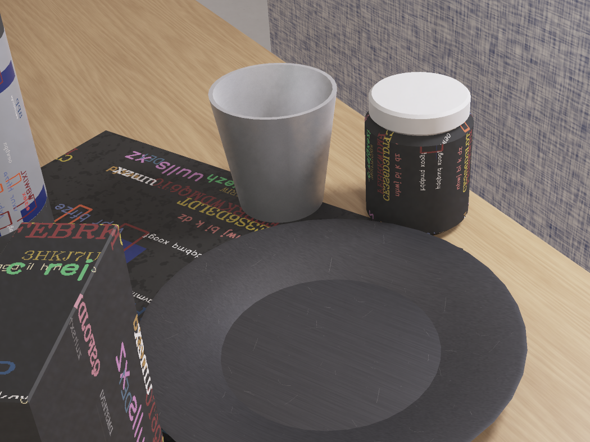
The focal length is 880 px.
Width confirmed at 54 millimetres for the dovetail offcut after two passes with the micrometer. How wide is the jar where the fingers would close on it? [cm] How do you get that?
Depth ~ 57.9 cm
Opposite edges: (365, 149), (471, 156)
Span in the image = sqrt((471 - 365)**2 + (156 - 149)**2) = 106 px
Real span = depth * span in the image / focal length = 57.9 * 106 / 880 = 7.0 cm
